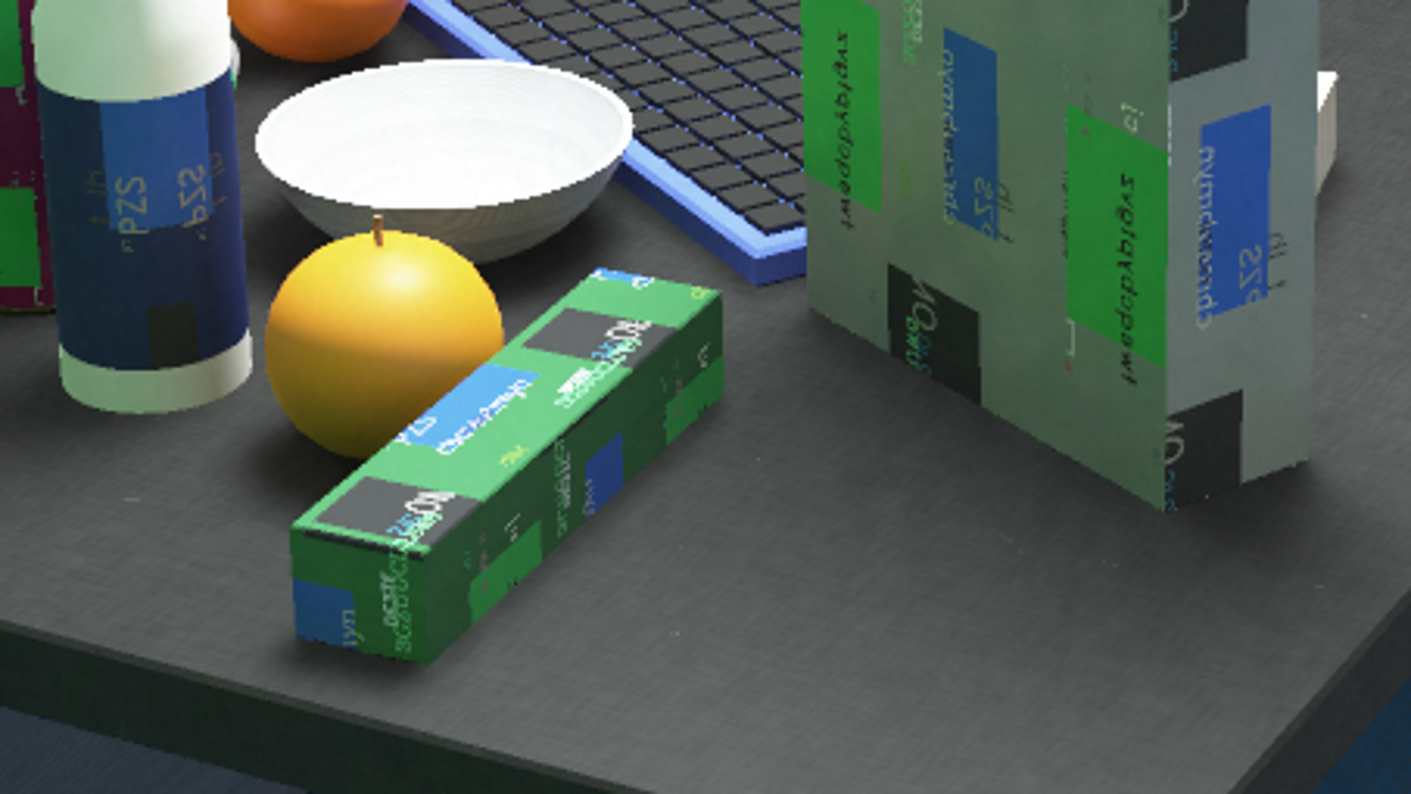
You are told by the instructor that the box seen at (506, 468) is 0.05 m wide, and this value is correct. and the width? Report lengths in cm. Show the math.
Actual size = 5.0 cm (your figure)
There's nothing to calculate: the width is 5.0 cm.
